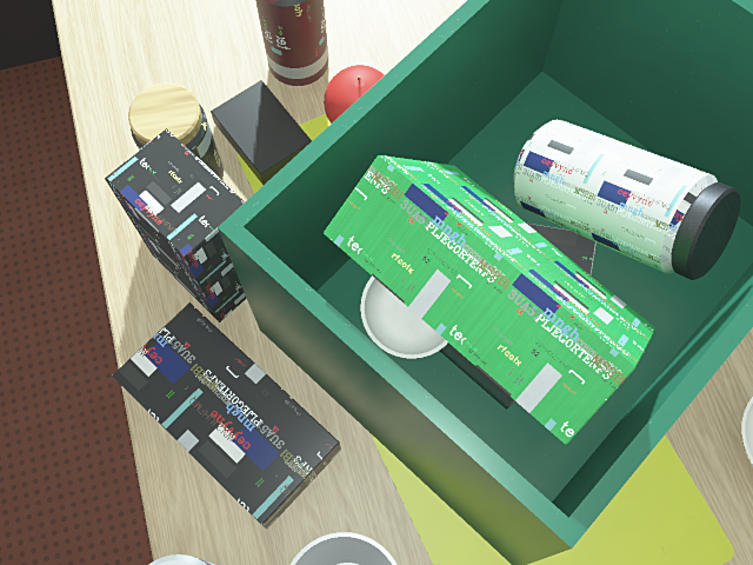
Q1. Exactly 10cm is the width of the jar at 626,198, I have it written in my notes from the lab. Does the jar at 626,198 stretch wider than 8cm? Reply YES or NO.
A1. YES

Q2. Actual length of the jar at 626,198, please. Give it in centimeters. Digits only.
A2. 22

